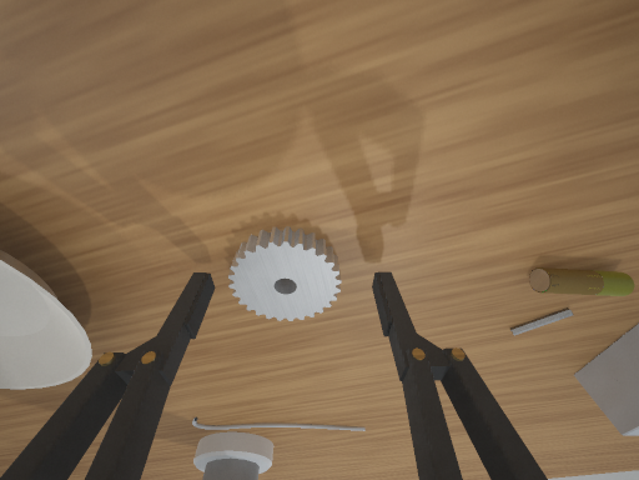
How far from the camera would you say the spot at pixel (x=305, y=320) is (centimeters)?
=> around 17.8 centimeters
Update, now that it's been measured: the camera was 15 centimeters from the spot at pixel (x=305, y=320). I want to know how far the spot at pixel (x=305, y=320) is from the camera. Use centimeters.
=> 15 centimeters
